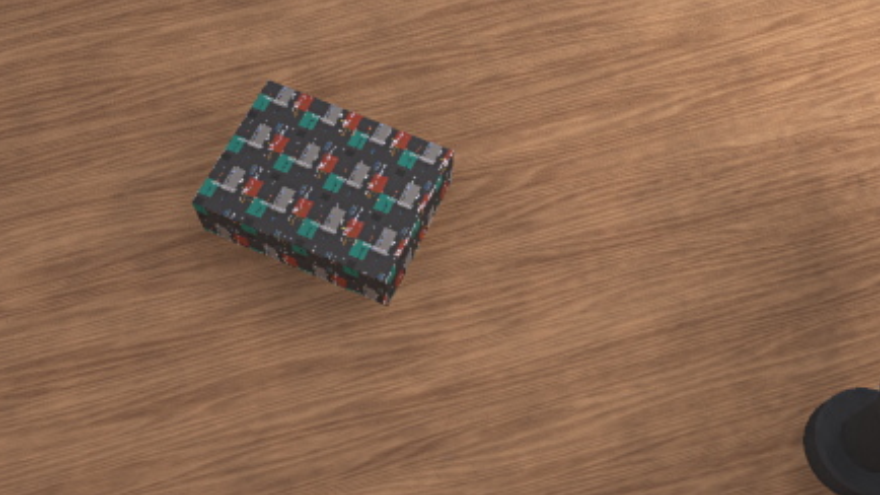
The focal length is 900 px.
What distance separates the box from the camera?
Along the camera's viewing axis, the box is 0.893 meters out.

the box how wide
The true width of the box is 0.217 meters.

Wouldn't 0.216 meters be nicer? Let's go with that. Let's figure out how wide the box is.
Edge to edge, the box spans 0.217 meters.

